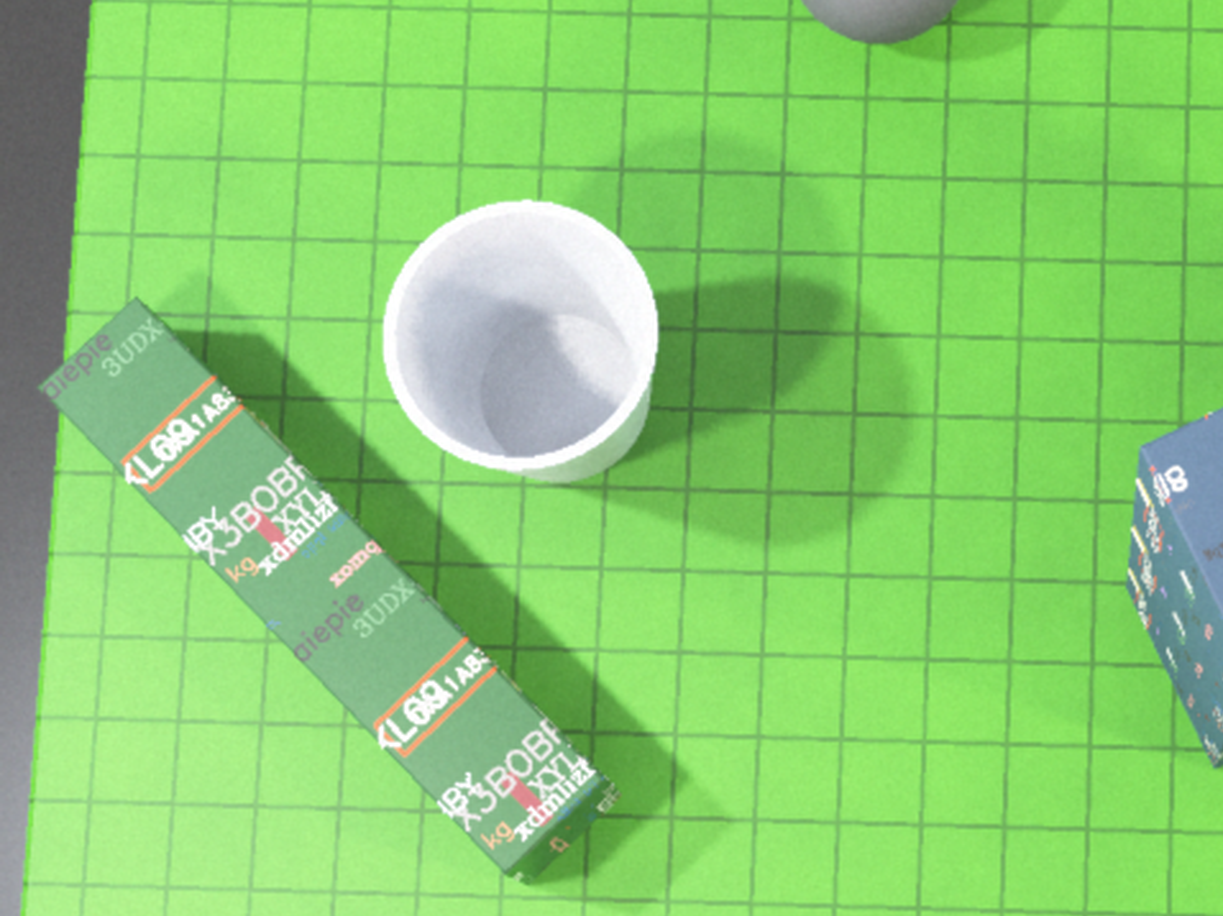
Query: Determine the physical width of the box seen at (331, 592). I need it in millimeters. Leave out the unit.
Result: 38
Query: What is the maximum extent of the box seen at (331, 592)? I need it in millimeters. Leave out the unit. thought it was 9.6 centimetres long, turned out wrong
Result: 197
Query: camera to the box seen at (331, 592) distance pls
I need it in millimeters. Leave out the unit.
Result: 1088
